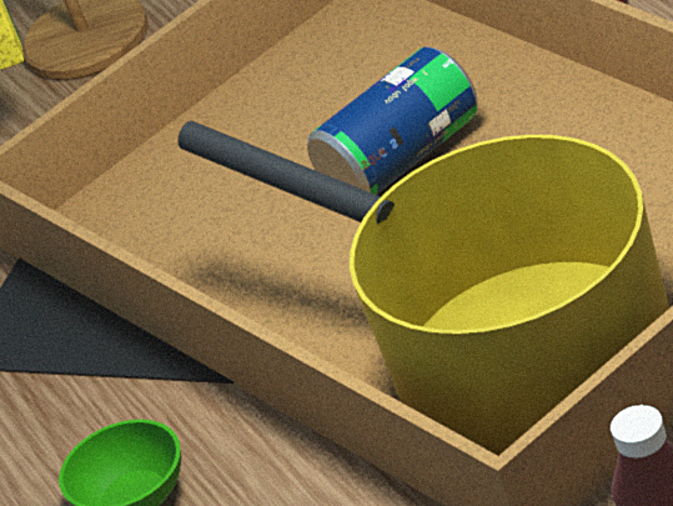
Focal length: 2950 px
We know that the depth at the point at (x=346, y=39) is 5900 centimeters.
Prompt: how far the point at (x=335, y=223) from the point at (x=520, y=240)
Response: roughly 18 centimeters

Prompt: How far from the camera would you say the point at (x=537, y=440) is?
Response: roughly 185 centimeters

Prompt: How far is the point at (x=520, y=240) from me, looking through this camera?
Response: roughly 208 centimeters

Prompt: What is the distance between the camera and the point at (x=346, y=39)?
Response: I think there's been a mix-up: it looks like 238 centimeters, not 5900 centimeters.

